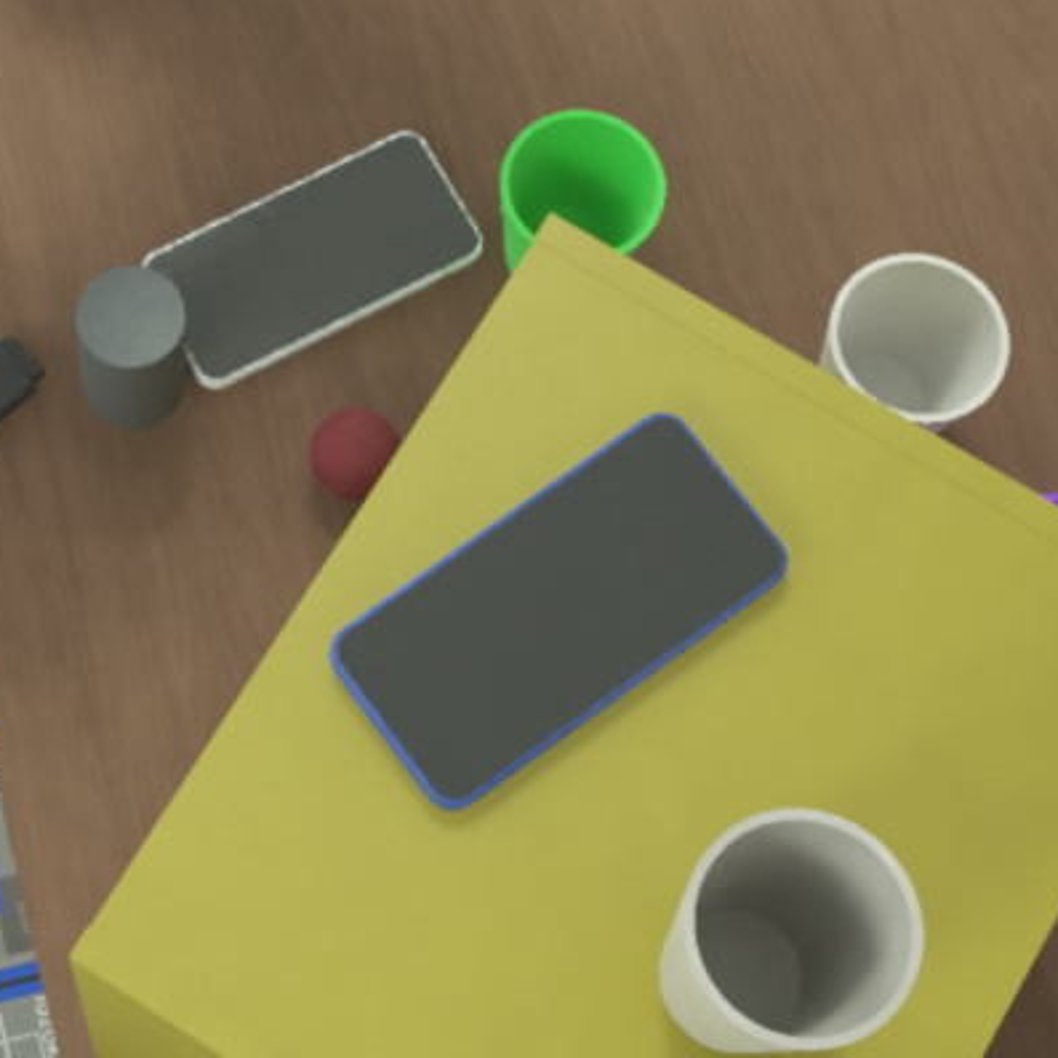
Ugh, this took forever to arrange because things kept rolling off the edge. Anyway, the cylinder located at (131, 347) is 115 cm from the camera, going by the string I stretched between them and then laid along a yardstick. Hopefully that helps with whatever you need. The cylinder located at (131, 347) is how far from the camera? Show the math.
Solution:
Distance ~ 115.0 cm, as given
Answer: 115.0 cm
